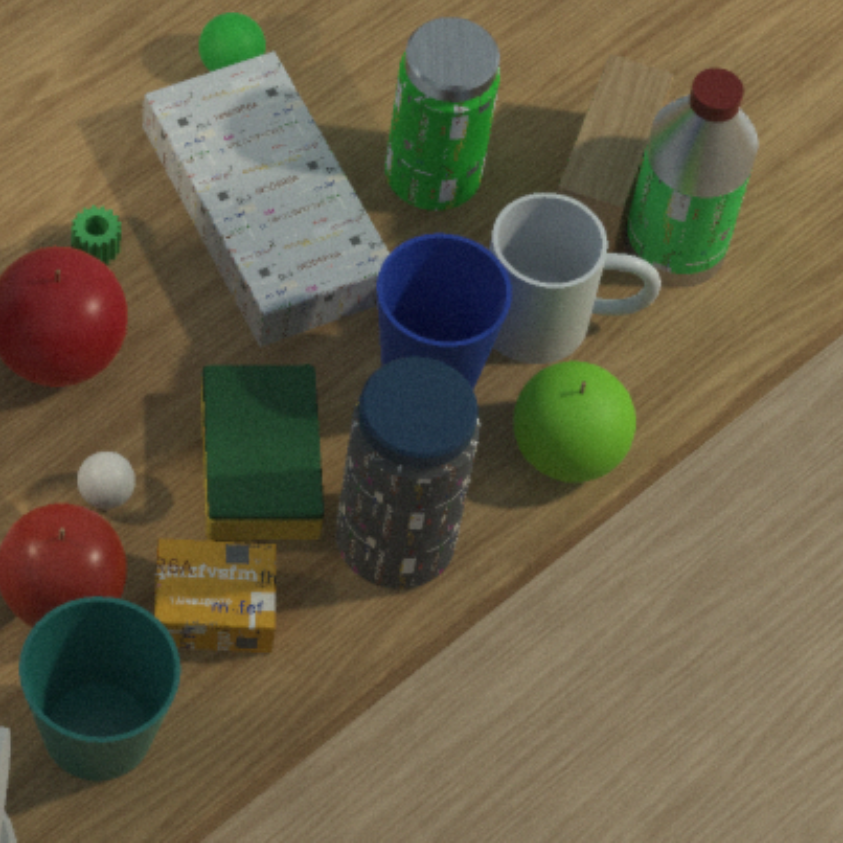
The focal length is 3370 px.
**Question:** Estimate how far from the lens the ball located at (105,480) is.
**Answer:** 1.95 metres

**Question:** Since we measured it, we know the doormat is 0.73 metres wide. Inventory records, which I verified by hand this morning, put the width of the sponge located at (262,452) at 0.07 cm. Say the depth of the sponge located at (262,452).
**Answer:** 1.97 metres

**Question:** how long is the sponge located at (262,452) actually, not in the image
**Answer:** 0.11 metres

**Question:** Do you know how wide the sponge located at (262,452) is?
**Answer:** I think there's been a mix-up: it looks like 0.07 metres, not 0.07 cm.

